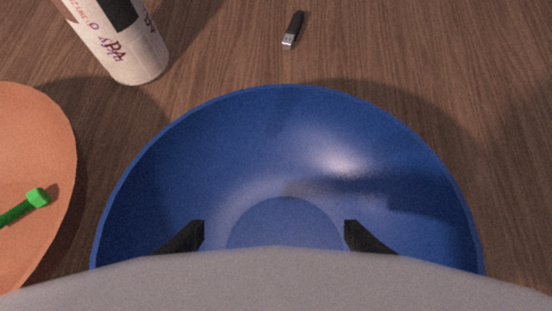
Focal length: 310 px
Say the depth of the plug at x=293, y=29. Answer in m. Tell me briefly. 0.27 meters or so.
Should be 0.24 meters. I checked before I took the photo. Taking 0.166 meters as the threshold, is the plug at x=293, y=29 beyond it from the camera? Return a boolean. True
